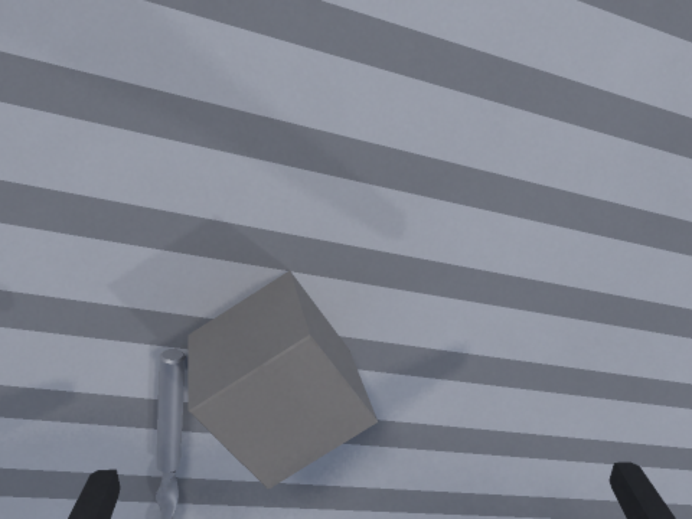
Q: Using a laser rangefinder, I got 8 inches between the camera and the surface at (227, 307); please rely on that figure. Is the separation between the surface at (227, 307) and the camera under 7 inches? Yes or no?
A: No.
